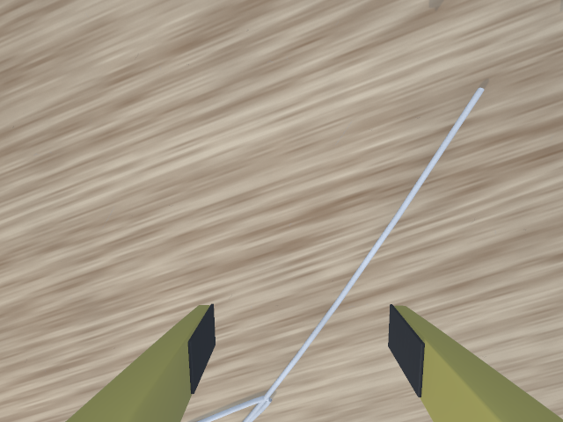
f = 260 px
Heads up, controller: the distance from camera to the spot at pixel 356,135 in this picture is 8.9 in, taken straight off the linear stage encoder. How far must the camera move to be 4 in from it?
4.9 in.
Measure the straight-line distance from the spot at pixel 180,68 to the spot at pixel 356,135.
6.5 in.
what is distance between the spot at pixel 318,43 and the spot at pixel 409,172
5.4 in.
